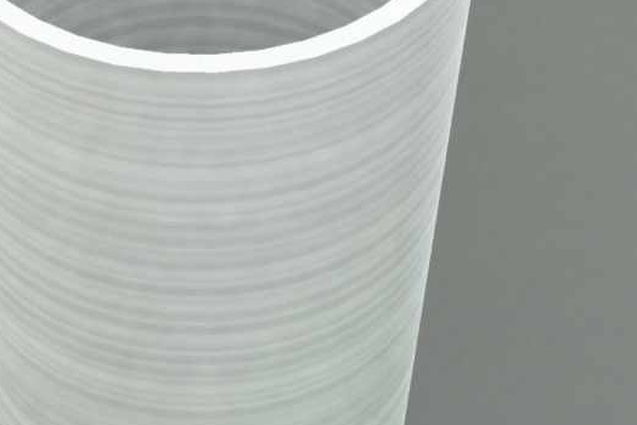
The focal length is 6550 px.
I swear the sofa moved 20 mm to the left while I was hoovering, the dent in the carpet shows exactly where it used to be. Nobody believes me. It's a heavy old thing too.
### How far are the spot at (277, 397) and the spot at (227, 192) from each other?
39 mm

